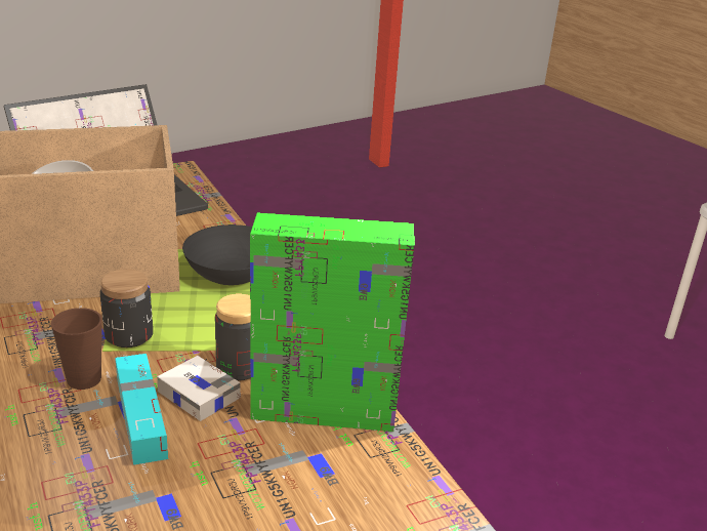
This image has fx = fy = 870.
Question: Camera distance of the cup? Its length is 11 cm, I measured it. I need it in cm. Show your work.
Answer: Real size ~ 11.0 cm (as stated)
Opposite edges: (76, 309), (76, 389)
Apparent size = 389 - 309 = 80 px
Distance = focal length * real size / apparent size = 870 * 11.0 / 80 = 119.6 cm
